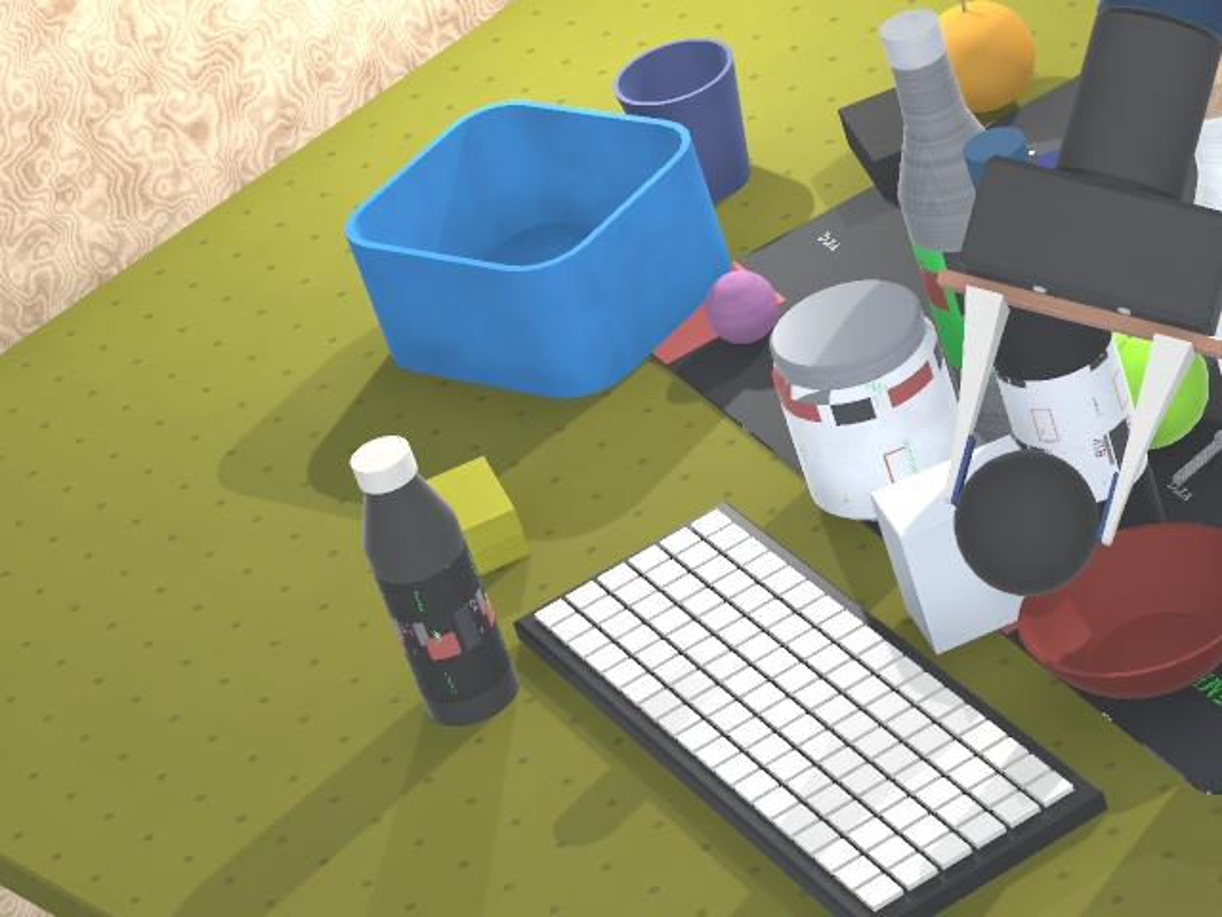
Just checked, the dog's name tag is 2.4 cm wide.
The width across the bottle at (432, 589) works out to 5 cm.
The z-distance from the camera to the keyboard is 229 cm.
